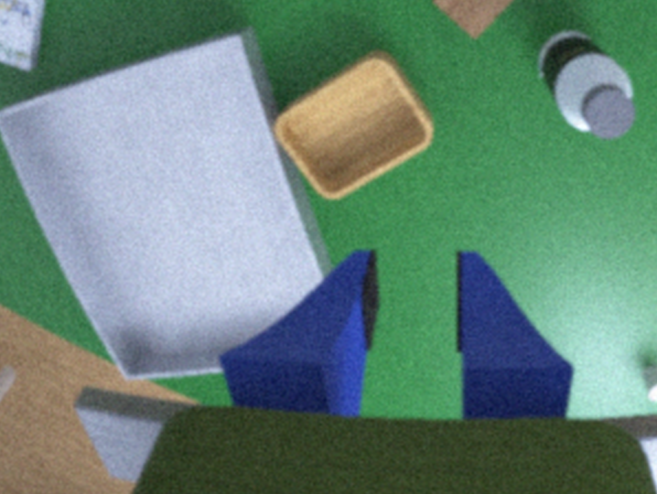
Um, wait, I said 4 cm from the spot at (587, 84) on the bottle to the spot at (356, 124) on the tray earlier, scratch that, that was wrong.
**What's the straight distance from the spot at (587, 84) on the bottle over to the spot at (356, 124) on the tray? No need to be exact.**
About 19 cm.

